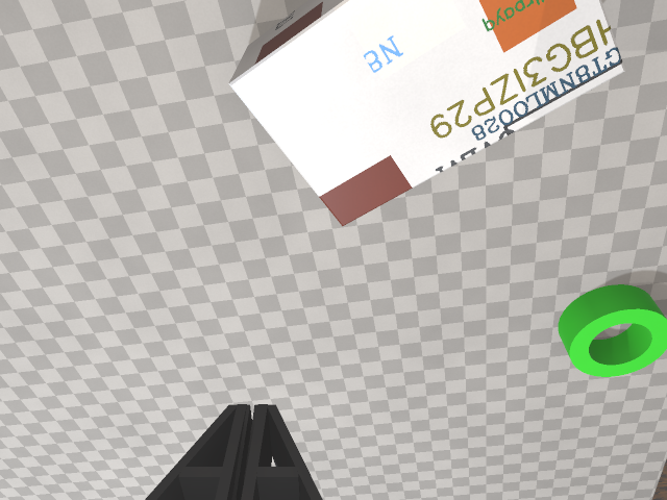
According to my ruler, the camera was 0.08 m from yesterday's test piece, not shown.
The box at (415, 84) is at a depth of 0.17 m.
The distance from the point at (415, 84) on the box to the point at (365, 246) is 0.11 m.
